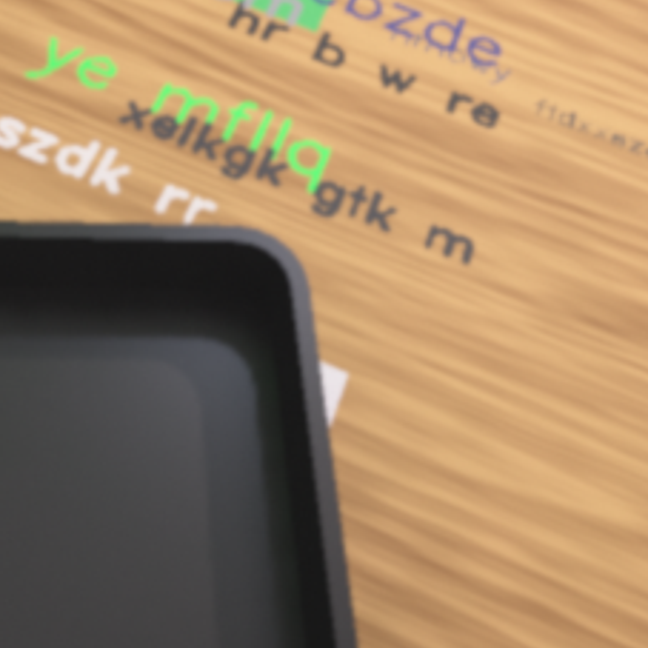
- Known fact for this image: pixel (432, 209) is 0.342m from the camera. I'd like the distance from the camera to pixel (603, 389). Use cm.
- 32.7 cm
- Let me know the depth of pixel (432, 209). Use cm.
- 34.2 cm
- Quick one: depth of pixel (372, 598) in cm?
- 28.4 cm
